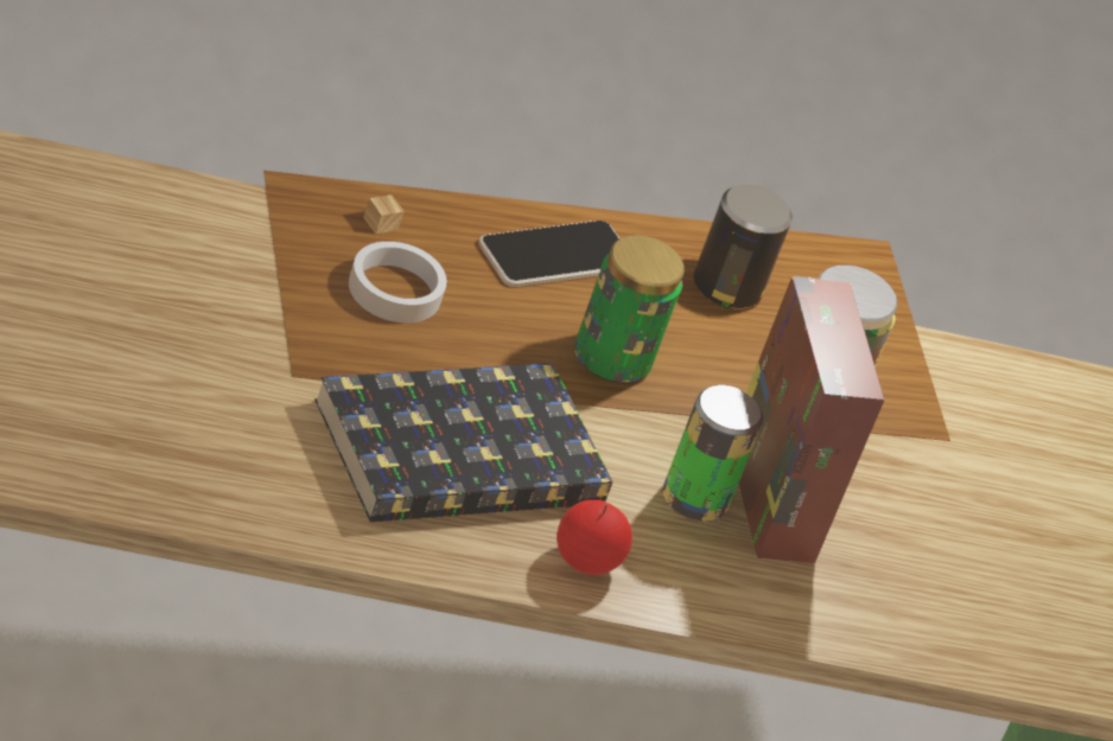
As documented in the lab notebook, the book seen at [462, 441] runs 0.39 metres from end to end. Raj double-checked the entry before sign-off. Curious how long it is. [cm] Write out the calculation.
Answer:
Actual size = 39.0 cm (your figure)
Answer: 39.0 cm
